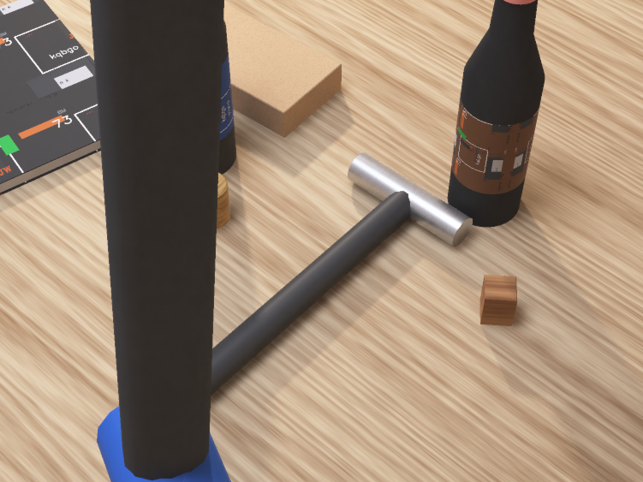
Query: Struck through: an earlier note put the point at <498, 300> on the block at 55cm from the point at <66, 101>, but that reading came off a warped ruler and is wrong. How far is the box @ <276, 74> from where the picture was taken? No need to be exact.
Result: 100cm, roughly.
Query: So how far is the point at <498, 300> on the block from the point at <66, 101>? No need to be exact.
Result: About 43cm.
